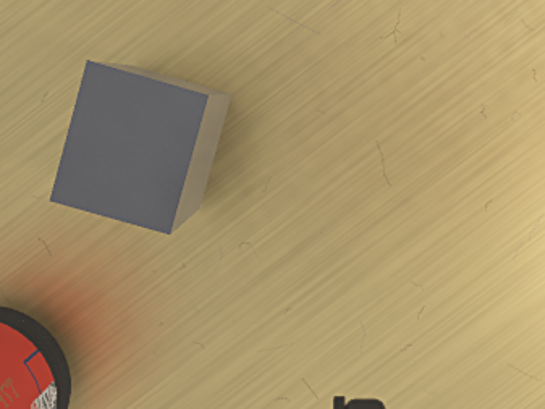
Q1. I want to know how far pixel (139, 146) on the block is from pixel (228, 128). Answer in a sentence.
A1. The 3D distance between pixel (139, 146) on the block and pixel (228, 128) comes to 5.5 centimetres.

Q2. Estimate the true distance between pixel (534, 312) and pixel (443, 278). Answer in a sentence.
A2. Measured point to point, pixel (534, 312) and pixel (443, 278) are 3.5 centimetres apart.

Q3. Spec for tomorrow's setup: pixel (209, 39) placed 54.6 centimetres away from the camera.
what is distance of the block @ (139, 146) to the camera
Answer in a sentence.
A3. The range from the camera to the block @ (139, 146) is 23.3 centimetres.

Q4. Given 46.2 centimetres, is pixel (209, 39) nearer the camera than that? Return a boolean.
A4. true

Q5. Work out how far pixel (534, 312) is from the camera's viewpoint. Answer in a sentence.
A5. The camera is separated from pixel (534, 312) by 28.3 centimetres.

